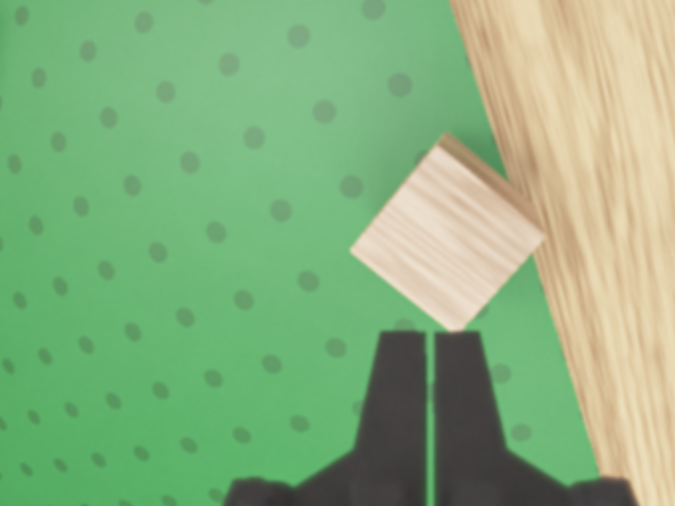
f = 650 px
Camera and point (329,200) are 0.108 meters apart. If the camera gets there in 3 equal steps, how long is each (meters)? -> It works out to 0.036 meters.
